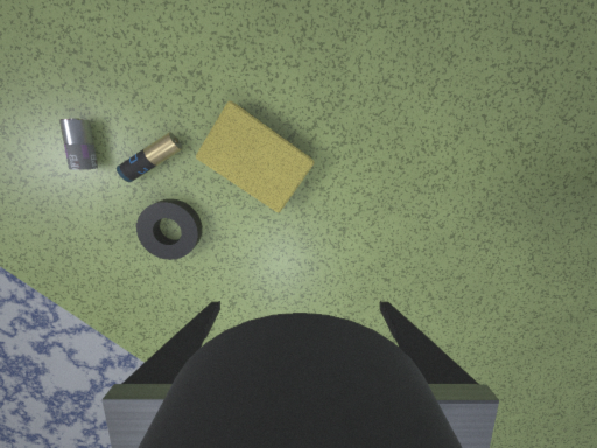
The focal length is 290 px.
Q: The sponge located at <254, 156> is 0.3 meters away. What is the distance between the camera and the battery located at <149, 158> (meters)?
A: 0.309
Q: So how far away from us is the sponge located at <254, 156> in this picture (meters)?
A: 0.3
